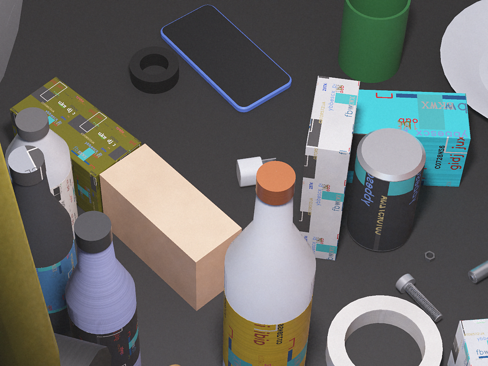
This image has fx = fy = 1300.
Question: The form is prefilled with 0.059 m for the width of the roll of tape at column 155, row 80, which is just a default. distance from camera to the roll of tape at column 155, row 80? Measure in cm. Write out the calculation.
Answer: True size ≈ 5.4 cm
Edge pixels: (129, 71), (178, 69)
Size in pixels = √((178 − 129)² + (71 − 69)²) = 49 px
Distance = focal length × true size / size in pixels = 1300 × 5.4 / 49 = 143.3 cm
